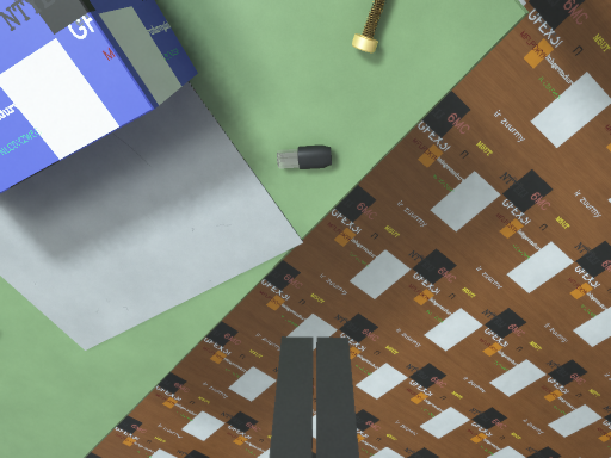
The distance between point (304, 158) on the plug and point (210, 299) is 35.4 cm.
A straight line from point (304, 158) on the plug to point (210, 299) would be 35.4 cm long.
